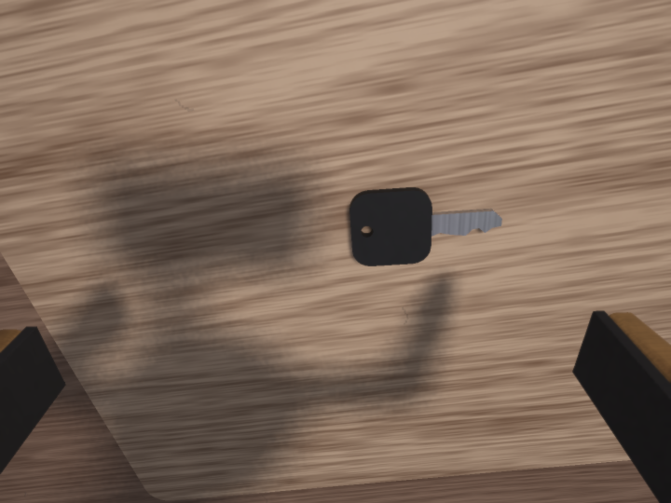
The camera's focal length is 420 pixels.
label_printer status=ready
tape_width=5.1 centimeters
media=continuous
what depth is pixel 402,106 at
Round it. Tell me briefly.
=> Somewhere near 12 centimeters.
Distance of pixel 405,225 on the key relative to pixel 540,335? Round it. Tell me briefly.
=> It comes to 7 centimeters.
